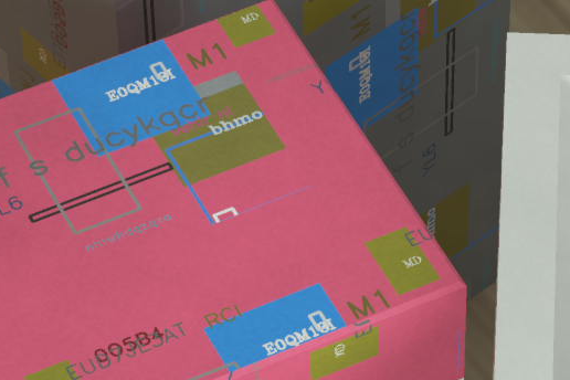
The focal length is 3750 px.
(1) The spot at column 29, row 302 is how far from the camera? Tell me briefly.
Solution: The depth of the spot at column 29, row 302 is 0.56 m.
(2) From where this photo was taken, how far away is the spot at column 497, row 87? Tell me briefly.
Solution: The spot at column 497, row 87 sits 0.721 m from the camera.
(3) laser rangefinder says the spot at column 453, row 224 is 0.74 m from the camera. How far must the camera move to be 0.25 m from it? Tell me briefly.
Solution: It works out to 0.49 m.
